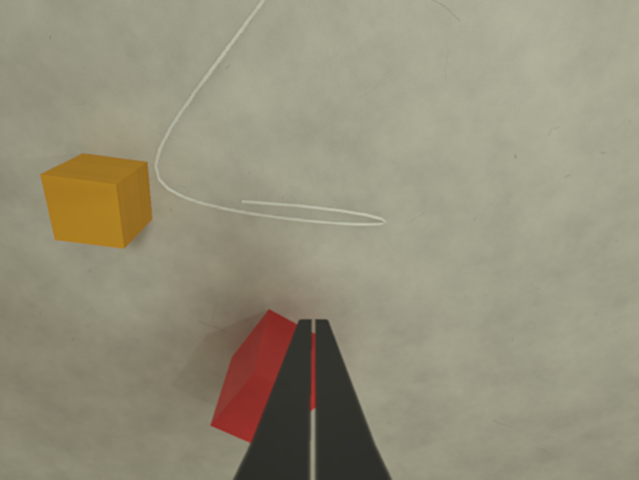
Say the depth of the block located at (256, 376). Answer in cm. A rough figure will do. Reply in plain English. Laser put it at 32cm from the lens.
The block located at (256, 376) is at a depth of 32cm.
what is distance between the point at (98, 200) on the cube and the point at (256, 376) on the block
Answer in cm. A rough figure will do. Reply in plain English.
A string stretched from the point at (98, 200) on the cube to the point at (256, 376) on the block would measure 18cm.
